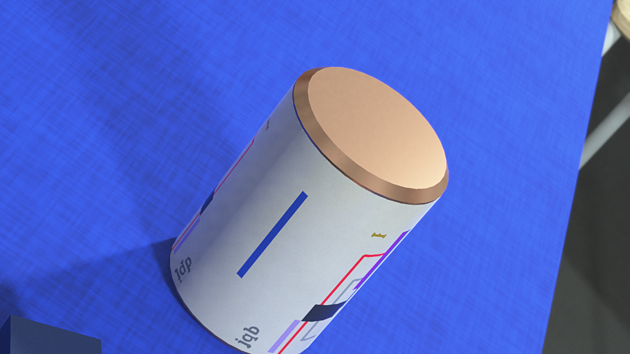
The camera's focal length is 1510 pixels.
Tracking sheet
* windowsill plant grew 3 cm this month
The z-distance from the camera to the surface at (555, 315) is 239 cm.
